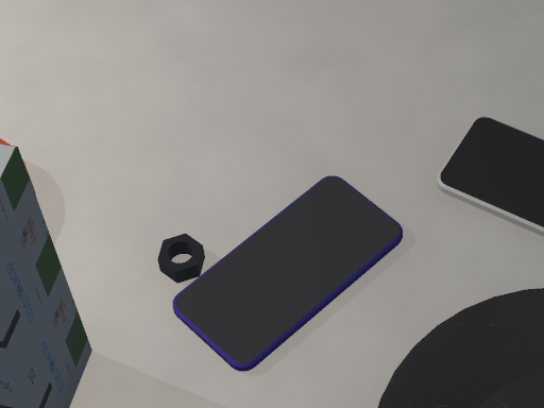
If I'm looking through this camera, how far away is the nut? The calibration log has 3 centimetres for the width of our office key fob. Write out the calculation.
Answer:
Actual size ~ 2.8 cm
Opposite edges: (159, 264), (203, 251)
Size in the image = sqrt((203 - 159)**2 + (264 - 251)**2) = 46 px
Focal length ~ 1240 px
Depth = focal length * actual size / size in the image = 1240 * 2.8 / 46 = 75.5 cm
